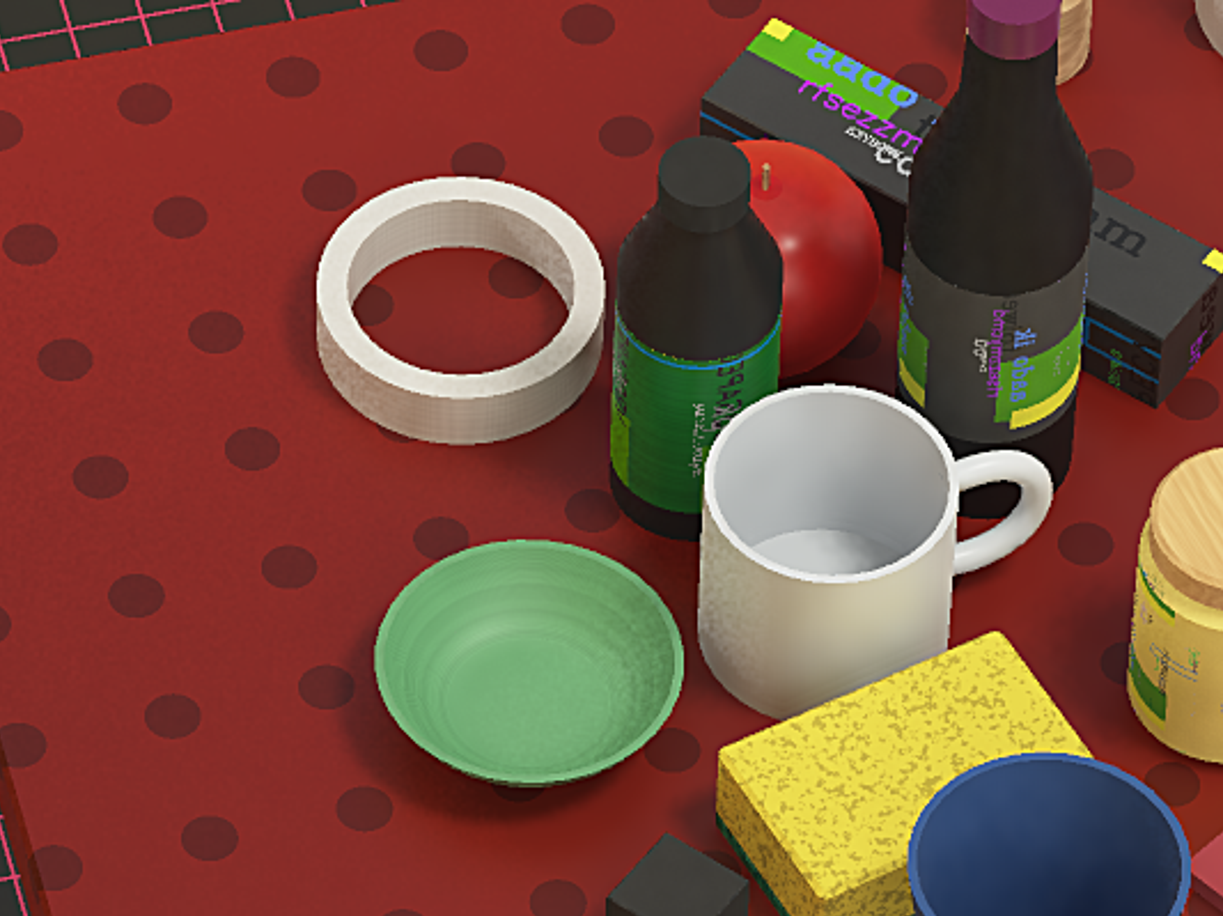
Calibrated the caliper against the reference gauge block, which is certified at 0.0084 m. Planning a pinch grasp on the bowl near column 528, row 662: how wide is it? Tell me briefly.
The true width of the bowl near column 528, row 662 is 0.1 m.
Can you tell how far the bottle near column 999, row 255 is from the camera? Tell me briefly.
The bottle near column 999, row 255 is at a depth of 4.14 m.
